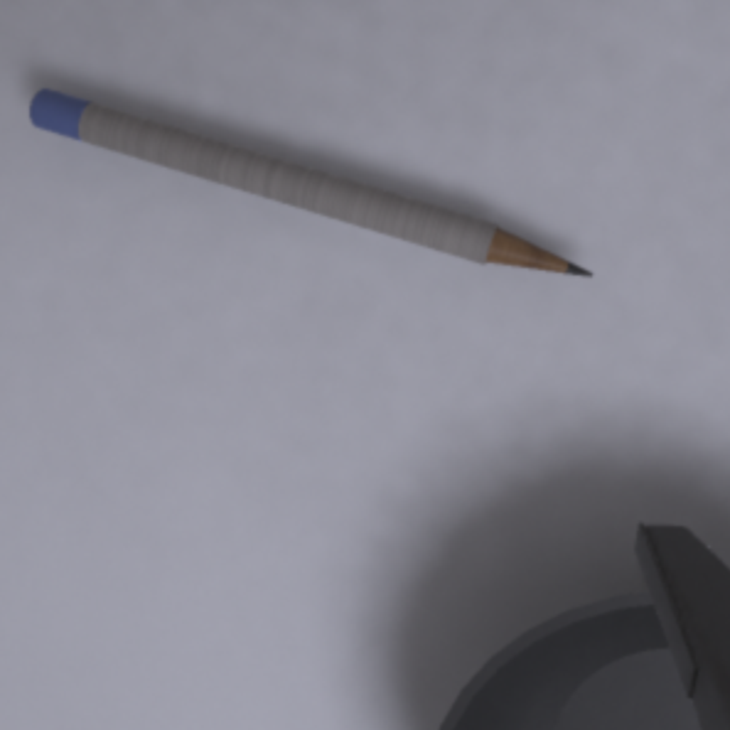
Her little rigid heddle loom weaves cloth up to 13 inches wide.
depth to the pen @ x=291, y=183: 9.6 inches
